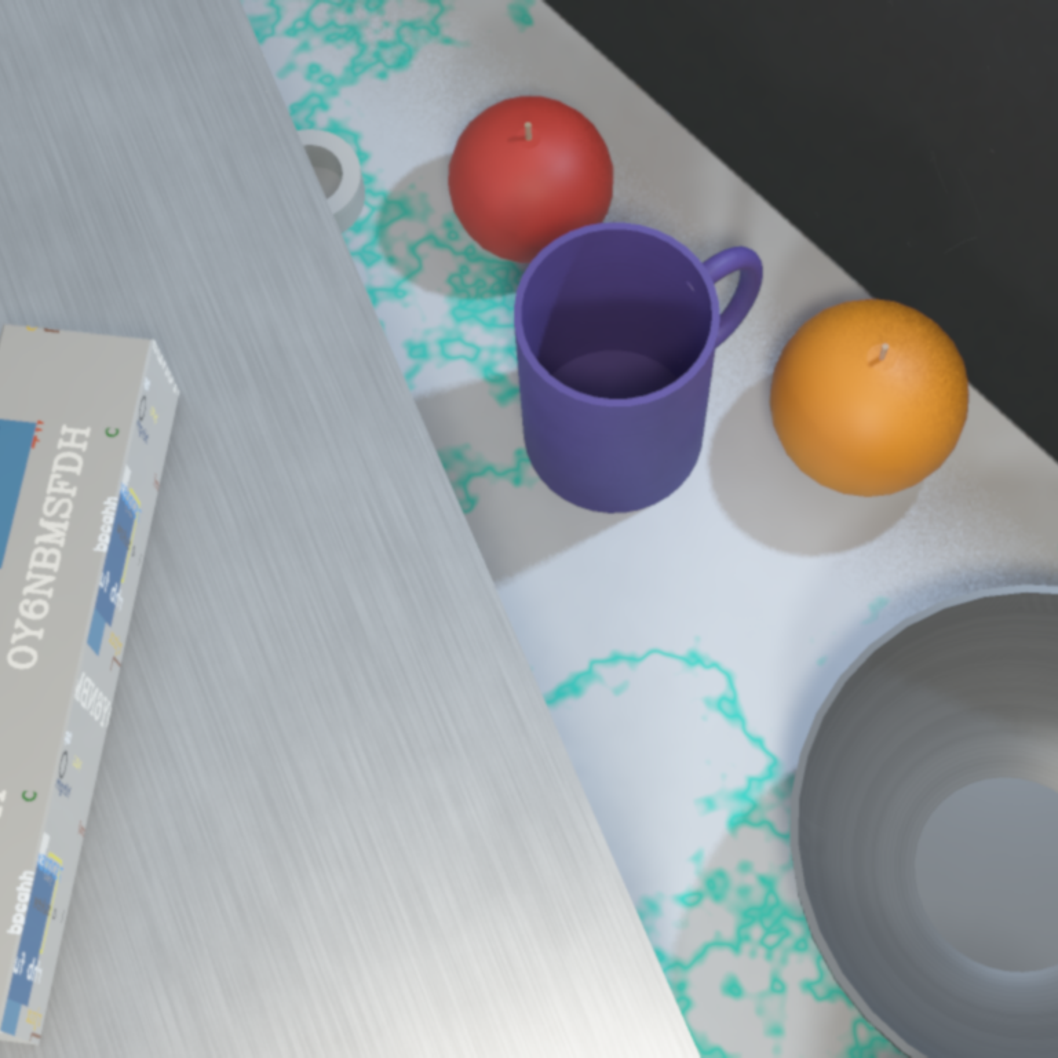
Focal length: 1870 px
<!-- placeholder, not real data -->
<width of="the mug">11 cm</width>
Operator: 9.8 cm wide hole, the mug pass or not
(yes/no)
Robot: yes
